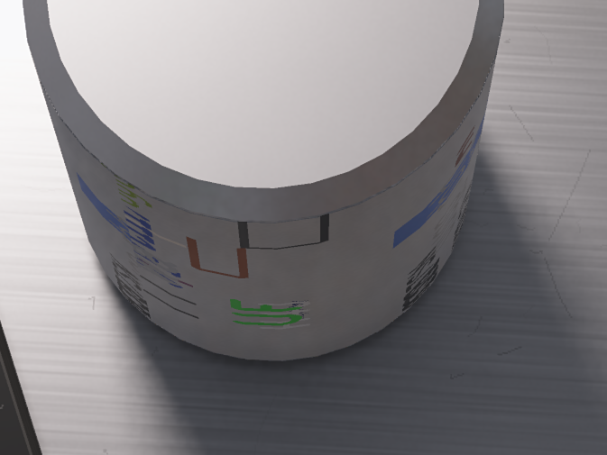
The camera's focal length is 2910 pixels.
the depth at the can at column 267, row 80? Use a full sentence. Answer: The range from the camera to the can at column 267, row 80 is 43.9 cm.
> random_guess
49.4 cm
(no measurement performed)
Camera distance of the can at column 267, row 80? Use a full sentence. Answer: The camera sees the can at column 267, row 80 at a depth of 43.9 cm.
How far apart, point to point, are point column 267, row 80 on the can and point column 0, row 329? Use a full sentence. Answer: The direct distance between point column 267, row 80 on the can and point column 0, row 329 works out to 11.6 cm.
